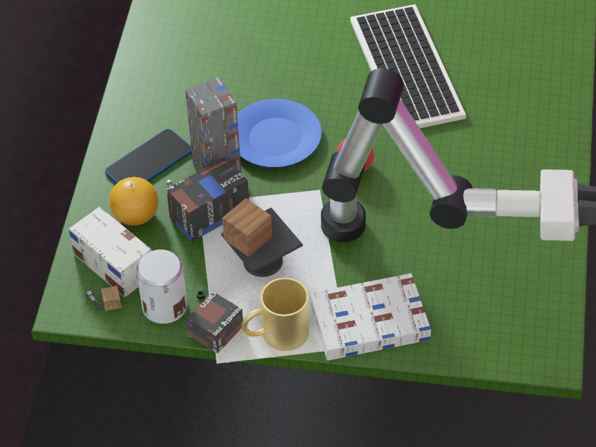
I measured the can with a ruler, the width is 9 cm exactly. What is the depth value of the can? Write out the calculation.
Physical size = 9.0 cm, as given
Edge pixels: (139, 289), (185, 283)
Apparent size = √((185 − 139)² + (289 − 283)²) = 46 px
Focal length ≈ 1600 px
Depth = focal length × physical size ÷ apparent size = 1600 × 9.0 ÷ 46 = 313.0 cm
